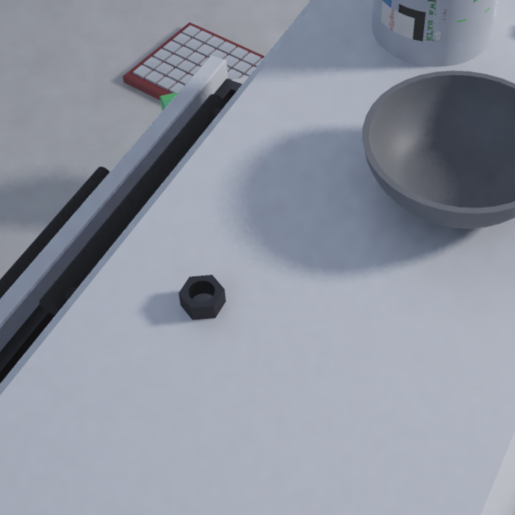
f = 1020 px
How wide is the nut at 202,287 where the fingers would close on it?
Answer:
about 18 mm
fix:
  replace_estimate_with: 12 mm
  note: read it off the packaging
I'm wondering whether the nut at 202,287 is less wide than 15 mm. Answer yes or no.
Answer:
yes
